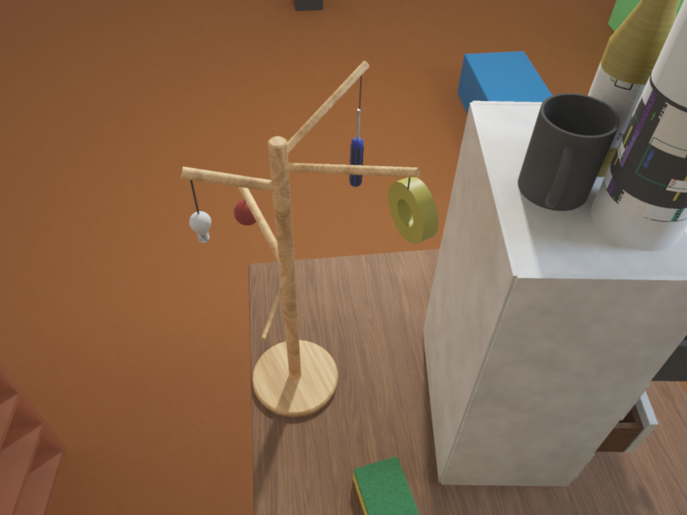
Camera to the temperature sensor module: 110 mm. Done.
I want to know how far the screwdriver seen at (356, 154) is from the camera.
779 mm

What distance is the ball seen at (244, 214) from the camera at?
929 mm

